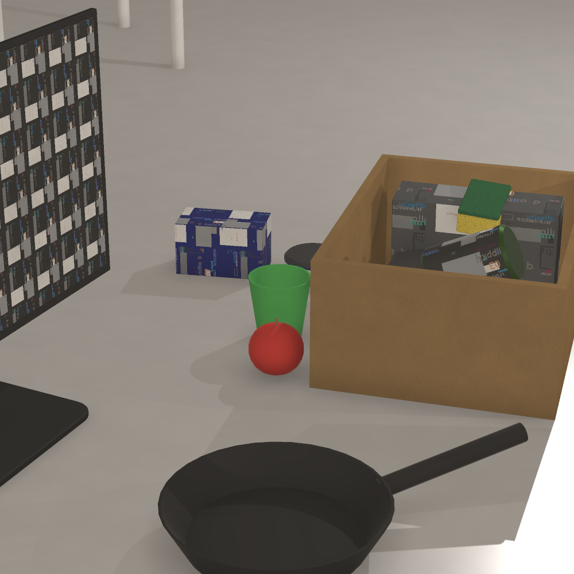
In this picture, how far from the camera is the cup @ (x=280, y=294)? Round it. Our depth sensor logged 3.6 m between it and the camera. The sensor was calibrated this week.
3.6 m
